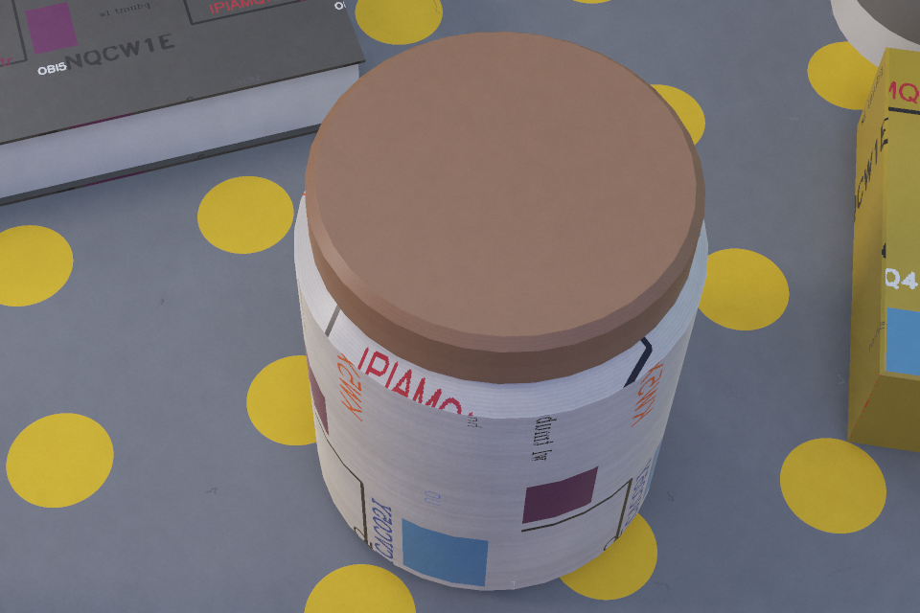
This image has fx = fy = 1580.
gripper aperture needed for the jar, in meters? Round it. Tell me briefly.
Around 0.08 m across.
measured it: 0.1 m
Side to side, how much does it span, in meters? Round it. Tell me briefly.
0.1 m wide.
